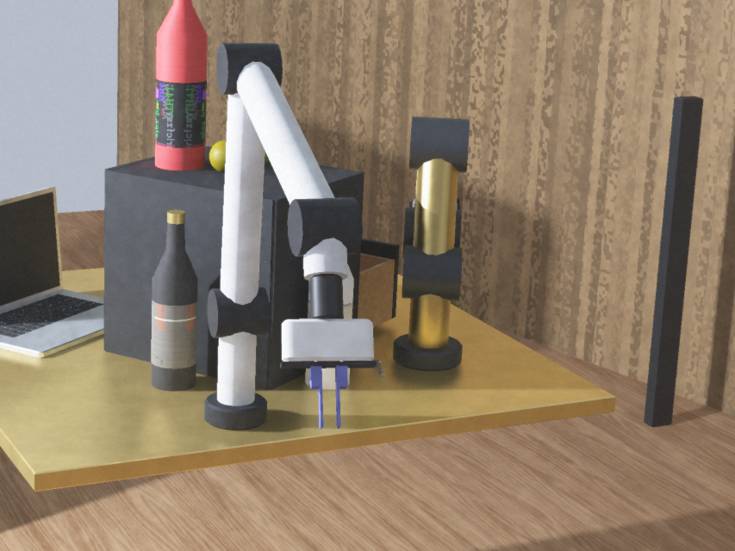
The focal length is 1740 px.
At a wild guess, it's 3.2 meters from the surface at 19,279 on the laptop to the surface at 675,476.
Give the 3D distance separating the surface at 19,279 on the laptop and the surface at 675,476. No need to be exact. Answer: 2.3 meters.
